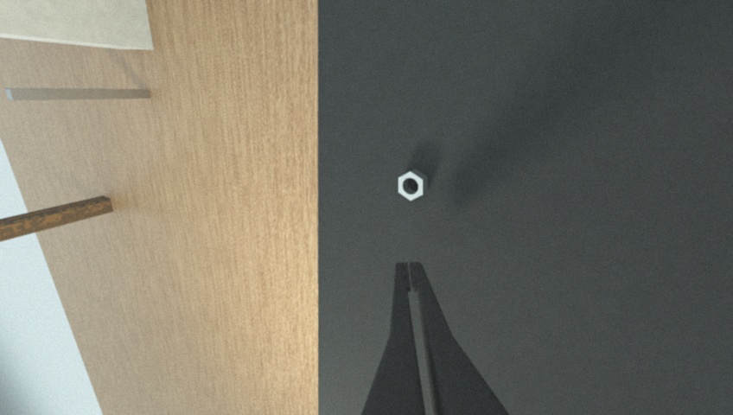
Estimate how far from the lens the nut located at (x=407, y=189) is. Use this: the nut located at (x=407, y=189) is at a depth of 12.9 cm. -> It's 12.9 cm.
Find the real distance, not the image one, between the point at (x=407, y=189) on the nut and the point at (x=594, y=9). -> I get 7.8 cm.
